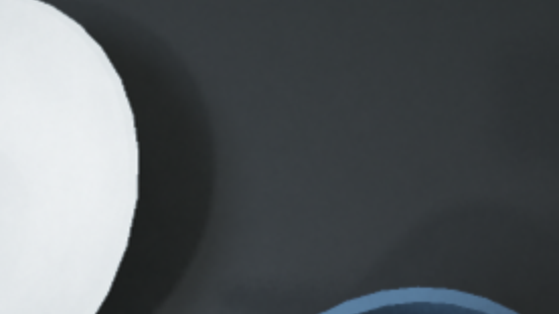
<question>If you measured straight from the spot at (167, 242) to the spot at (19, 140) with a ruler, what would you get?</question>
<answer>About 8 cm</answer>
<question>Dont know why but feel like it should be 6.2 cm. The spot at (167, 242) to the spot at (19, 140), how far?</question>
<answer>About 8 cm</answer>
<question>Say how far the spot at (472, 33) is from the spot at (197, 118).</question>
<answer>About 14.9 cm</answer>
